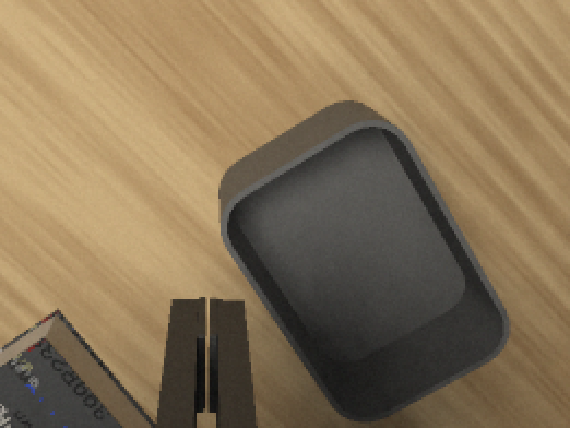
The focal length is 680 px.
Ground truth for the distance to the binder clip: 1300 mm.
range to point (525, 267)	323 mm
